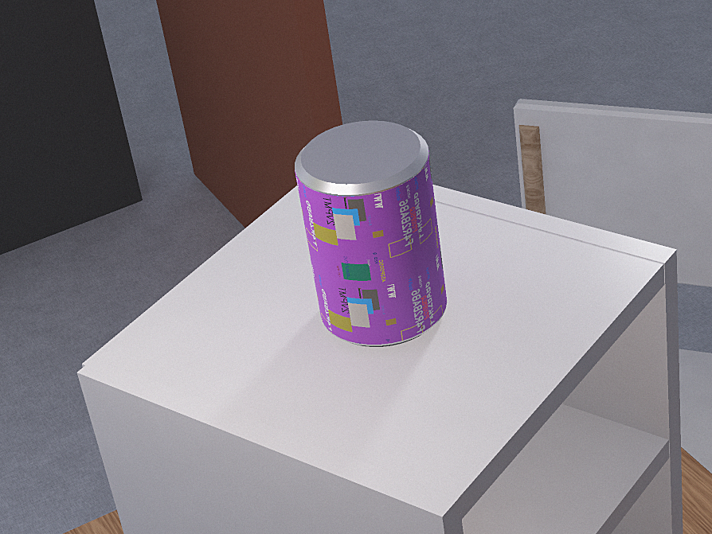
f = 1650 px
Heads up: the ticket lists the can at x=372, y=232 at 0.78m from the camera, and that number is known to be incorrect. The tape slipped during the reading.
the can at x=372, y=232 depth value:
0.887m
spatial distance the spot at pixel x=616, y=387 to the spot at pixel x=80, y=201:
2.744m
